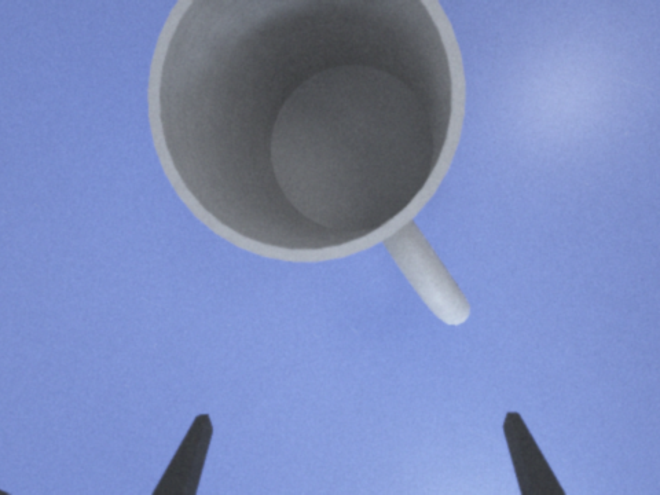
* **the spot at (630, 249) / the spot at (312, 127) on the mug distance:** 14 cm.
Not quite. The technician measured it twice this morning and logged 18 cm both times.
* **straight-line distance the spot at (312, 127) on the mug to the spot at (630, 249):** 18 cm.
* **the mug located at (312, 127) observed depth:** 25 cm.
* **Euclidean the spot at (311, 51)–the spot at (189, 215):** 12 cm.
